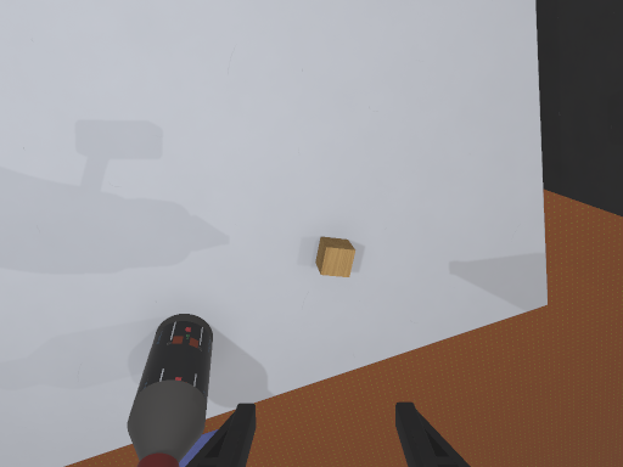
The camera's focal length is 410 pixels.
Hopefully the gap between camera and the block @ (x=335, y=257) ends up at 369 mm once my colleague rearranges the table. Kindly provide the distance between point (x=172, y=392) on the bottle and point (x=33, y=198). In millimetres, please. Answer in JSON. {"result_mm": 220}
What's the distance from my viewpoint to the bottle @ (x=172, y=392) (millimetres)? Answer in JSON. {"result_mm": 332}
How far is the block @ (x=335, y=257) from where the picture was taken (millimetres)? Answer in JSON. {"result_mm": 416}
